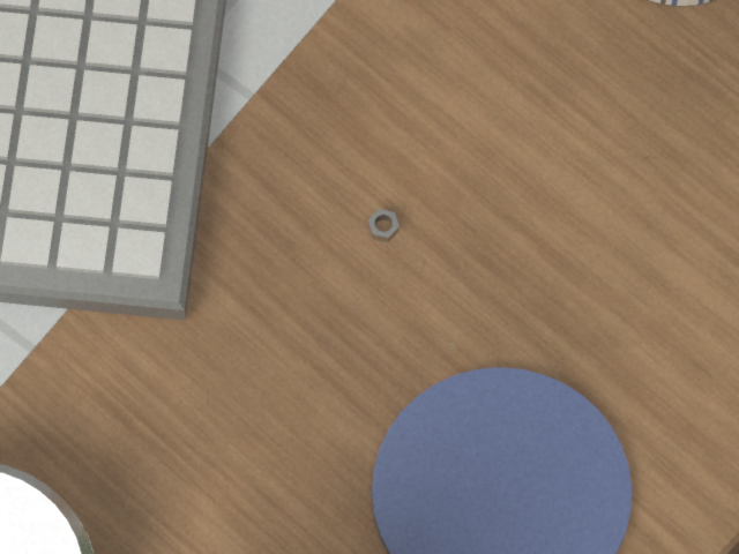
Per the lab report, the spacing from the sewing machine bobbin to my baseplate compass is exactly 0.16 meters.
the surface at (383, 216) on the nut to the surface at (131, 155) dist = 0.09 meters
